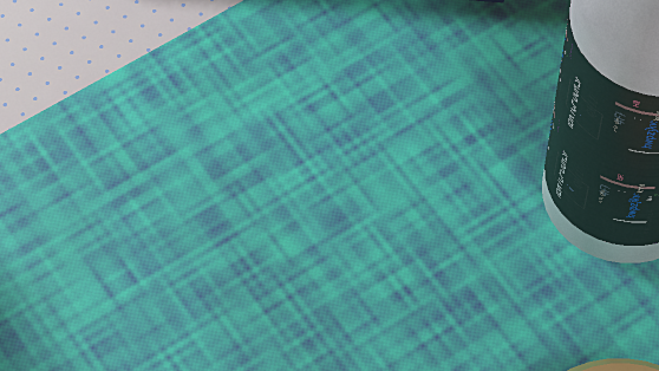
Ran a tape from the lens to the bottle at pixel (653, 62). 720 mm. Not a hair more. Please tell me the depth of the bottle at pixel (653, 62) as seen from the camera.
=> 720 mm
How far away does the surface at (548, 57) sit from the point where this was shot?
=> Approx. 882 mm
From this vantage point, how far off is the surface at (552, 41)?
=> Approx. 886 mm
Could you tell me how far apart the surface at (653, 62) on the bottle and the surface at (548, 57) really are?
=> Approx. 164 mm
